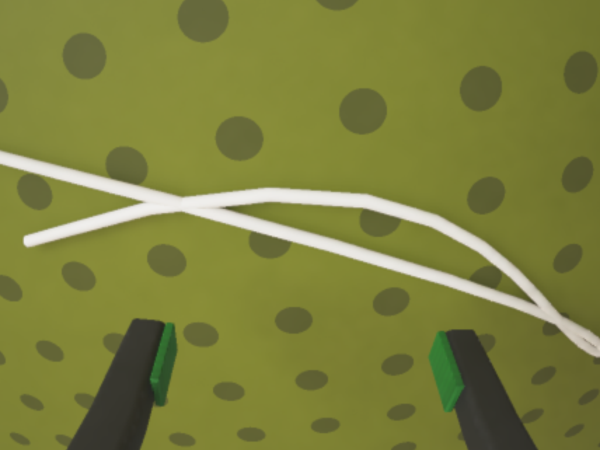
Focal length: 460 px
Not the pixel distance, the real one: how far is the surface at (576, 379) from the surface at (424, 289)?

About 107 millimeters apart.

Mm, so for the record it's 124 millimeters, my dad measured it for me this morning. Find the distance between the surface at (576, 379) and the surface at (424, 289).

The stated value is 124 millimeters.

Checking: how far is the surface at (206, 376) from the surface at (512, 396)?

I get 151 millimeters.

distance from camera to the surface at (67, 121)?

The depth is 128 millimeters.

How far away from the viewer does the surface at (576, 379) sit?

208 millimeters.

